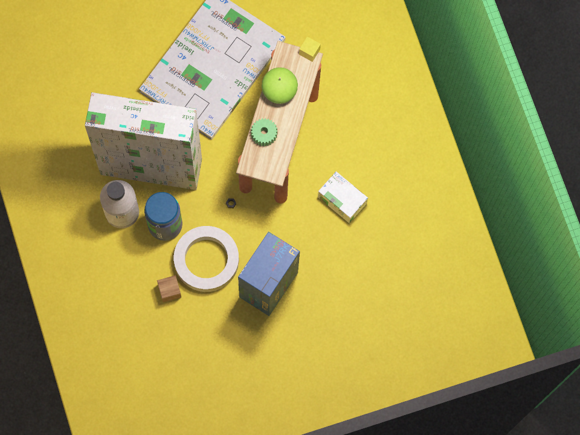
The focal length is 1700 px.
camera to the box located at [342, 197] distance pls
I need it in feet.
Roughly 9.9 ft.
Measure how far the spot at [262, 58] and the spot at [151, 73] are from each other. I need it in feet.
Close to 0.7 ft.
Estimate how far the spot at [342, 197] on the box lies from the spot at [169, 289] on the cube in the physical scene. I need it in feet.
Estimated: 1.1 ft.
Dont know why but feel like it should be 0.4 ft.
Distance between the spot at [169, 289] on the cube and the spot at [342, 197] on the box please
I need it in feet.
Somewhere around 1.1 ft.
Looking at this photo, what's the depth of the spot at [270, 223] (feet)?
Maybe 10 ft.
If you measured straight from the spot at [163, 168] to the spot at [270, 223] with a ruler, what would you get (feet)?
Roughly 0.7 ft.
